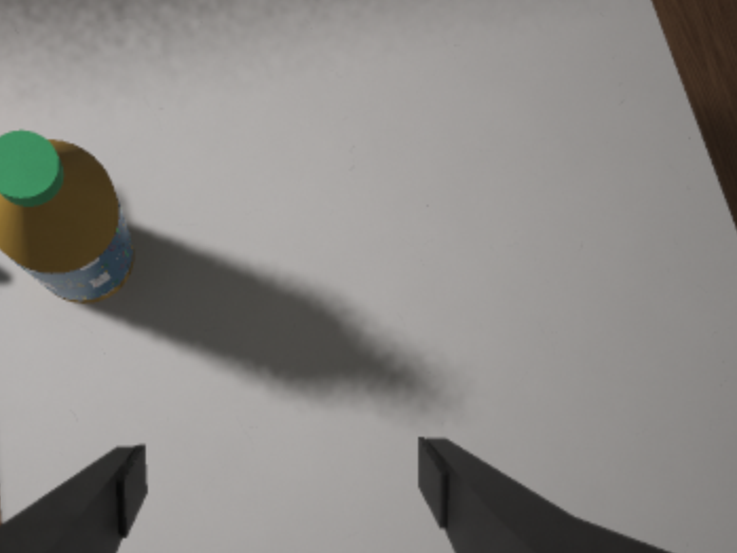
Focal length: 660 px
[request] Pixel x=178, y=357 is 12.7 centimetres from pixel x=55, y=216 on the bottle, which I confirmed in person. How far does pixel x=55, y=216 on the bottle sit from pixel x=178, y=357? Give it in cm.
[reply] 12.7
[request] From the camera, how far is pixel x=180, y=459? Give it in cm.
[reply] 31.7
